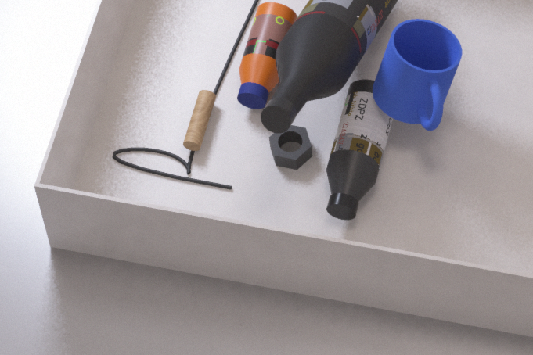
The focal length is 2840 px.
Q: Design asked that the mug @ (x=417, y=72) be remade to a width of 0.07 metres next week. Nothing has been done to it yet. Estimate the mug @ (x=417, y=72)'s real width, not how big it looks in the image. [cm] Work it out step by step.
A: Depth ≈ 279.8 cm
Edges: (382, 60), (450, 82)
Apparent span = sqrt((450 - 382)^2 + (82 - 60)^2) = 71 px
Real span = depth * apparent span / focal length = 279.8 * 71 / 2840 = 7.0 cm
